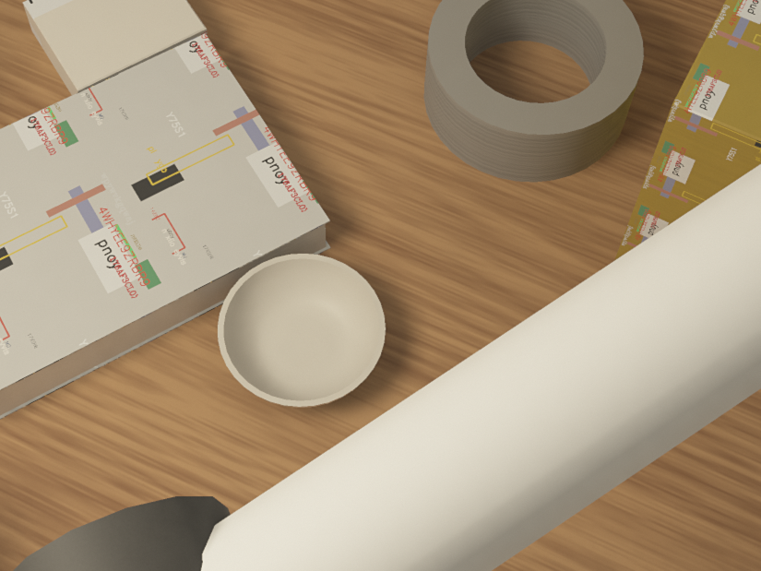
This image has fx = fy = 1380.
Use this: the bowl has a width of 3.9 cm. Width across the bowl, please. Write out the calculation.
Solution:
Real size ≈ 3.9 cm (given)
So the width is 3.9 cm.
